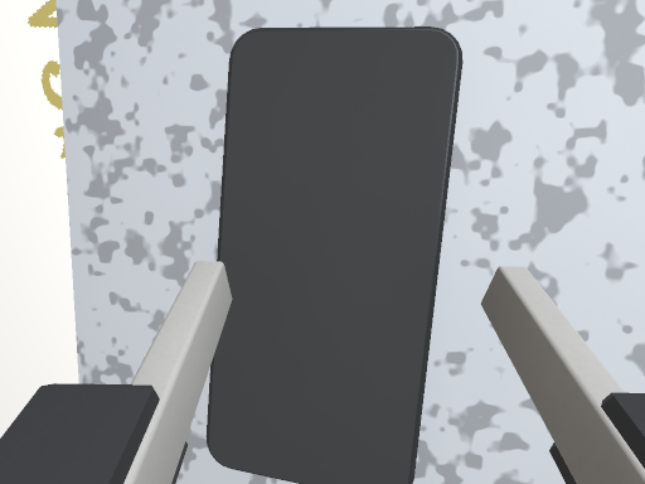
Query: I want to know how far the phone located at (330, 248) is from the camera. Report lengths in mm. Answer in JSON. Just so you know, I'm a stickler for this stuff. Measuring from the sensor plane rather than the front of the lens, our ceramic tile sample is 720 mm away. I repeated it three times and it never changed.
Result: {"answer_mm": 93}
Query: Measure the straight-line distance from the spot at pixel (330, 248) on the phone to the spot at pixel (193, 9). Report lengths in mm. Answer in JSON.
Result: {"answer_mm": 94}
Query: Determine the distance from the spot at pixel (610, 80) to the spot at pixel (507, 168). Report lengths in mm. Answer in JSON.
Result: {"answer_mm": 35}
